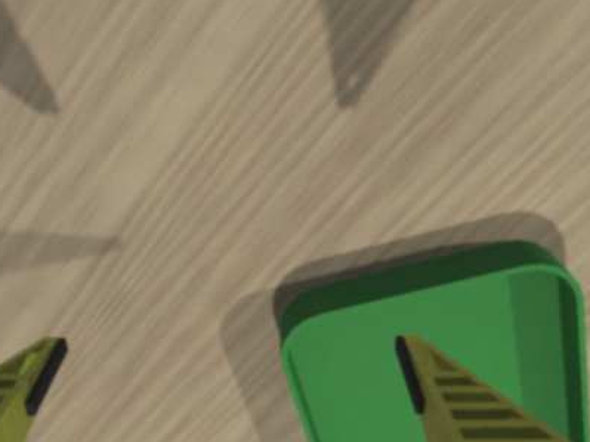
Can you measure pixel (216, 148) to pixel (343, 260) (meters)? That's roughly 0.06 metres.
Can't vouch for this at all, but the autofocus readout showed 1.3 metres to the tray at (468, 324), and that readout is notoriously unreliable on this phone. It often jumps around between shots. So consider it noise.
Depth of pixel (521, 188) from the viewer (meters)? Looks like 0.198 metres.
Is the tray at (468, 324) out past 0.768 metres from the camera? No.
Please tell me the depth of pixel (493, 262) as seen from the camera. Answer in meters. Close to 0.197 metres.
